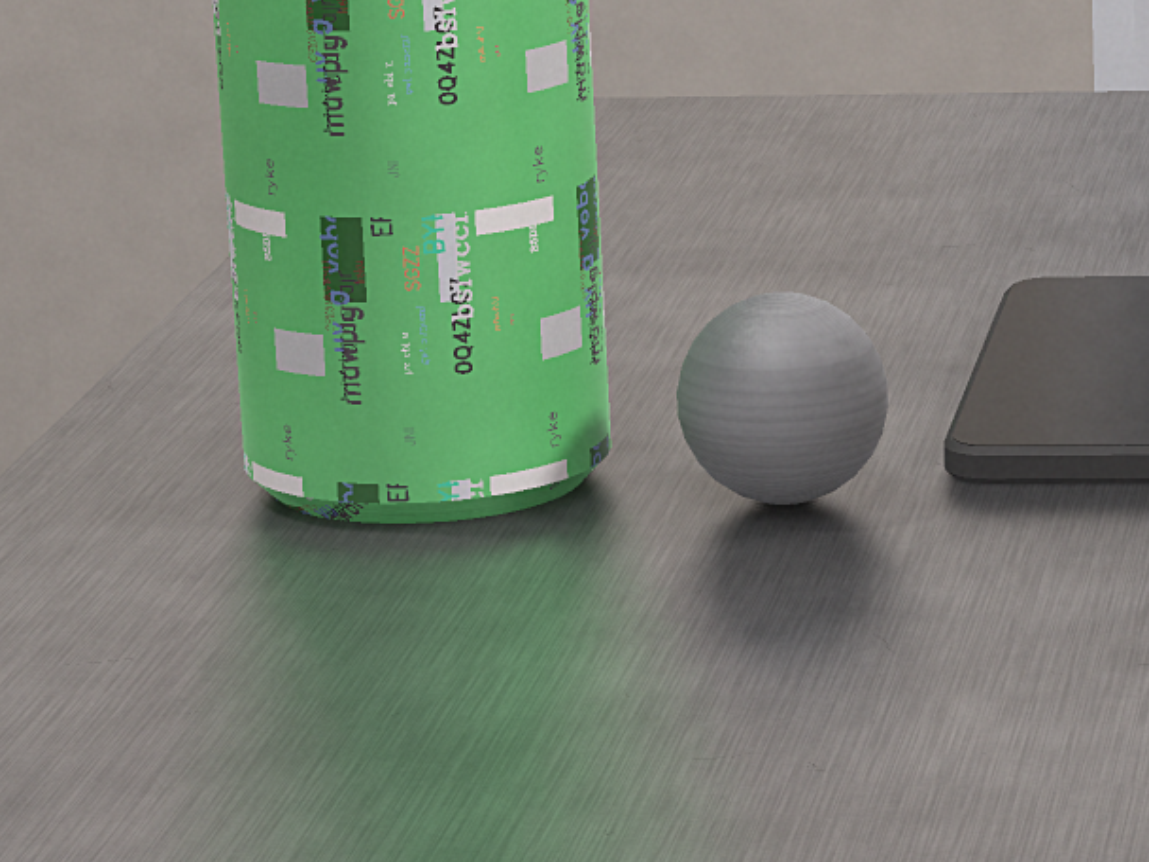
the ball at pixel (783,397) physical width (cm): 4.3
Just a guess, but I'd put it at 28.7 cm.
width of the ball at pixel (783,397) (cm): 4.3
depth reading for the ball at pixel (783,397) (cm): 112
